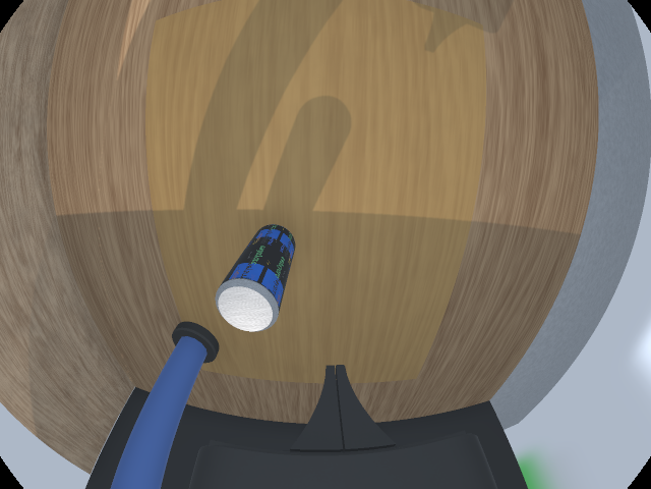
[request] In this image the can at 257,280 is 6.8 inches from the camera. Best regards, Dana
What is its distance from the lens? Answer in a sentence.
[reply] The depth is 6.8 inches.
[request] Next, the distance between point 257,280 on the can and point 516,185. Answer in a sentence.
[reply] It comes to 14 inches.
